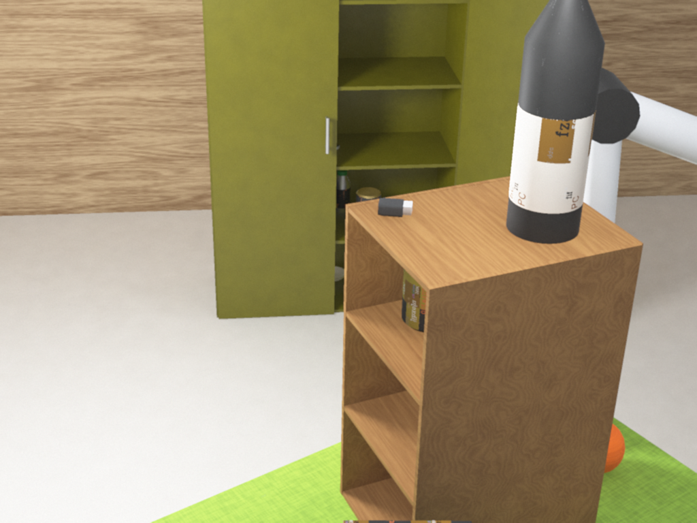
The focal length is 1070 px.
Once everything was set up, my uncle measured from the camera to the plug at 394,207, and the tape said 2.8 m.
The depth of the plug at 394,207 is 2.8 m.
